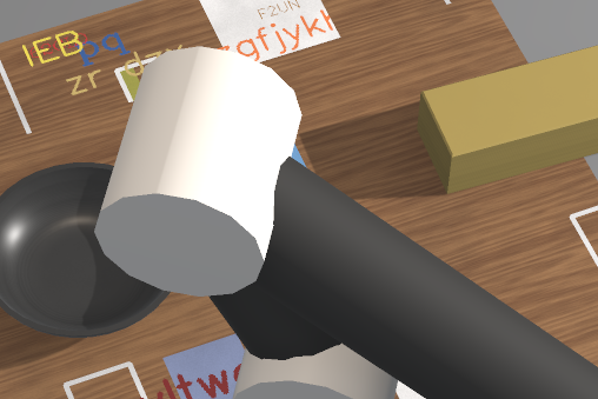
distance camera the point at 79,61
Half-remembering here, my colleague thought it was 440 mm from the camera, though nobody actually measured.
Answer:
1288 mm
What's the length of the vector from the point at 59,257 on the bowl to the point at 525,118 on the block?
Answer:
244 mm
